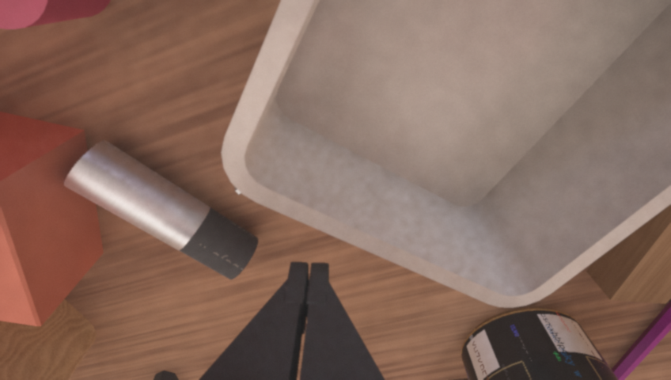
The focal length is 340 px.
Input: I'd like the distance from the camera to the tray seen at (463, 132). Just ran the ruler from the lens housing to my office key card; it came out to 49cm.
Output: Roughly 12.4cm.
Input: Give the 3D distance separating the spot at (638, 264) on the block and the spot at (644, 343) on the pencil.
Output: Roughly 8.7cm.
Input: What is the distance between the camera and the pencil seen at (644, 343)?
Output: Roughly 18.8cm.
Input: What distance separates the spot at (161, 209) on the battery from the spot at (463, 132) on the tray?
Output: Roughly 11.5cm.
